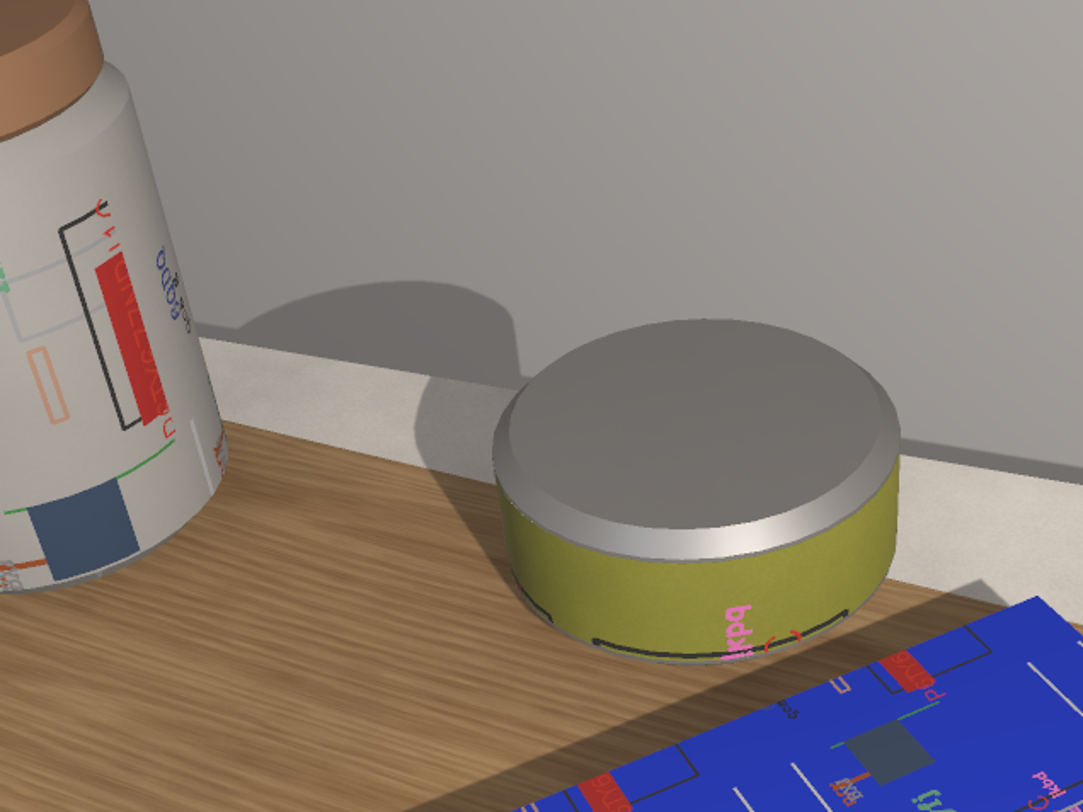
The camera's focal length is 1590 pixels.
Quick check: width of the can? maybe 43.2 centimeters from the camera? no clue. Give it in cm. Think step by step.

Distance from the camera ≈ 31.8 cm
Edges: (498, 491), (898, 491)
Span in pixels = 898 − 498 = 400 px
Actual span = distance from the camera × span in pixels ÷ focal length = 31.8 × 400 ÷ 1590 = 8.0 cm
